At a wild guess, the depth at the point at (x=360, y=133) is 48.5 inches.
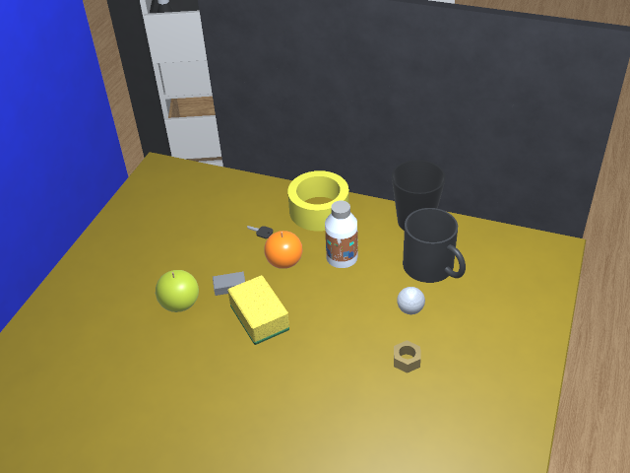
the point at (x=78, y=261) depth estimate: 52.7 inches
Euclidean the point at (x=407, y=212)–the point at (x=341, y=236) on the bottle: 5.3 inches
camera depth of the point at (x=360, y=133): 67.8 inches
